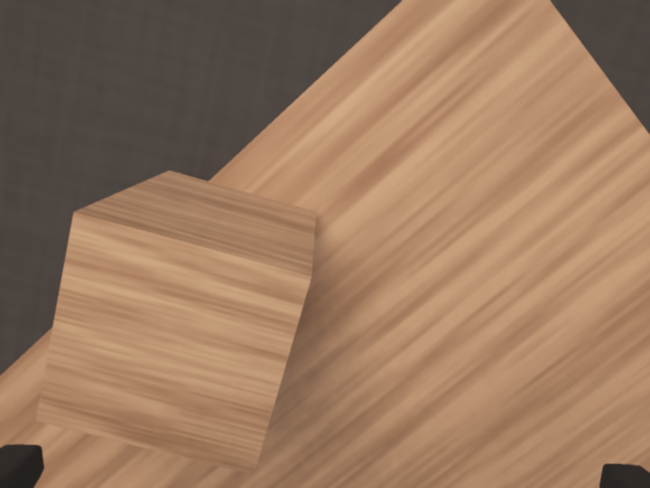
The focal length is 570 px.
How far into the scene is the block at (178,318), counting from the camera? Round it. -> 12 centimeters
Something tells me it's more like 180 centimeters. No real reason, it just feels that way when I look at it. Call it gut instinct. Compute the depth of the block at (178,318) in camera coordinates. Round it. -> 12 centimeters
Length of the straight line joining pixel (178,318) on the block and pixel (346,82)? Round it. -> 9 centimeters
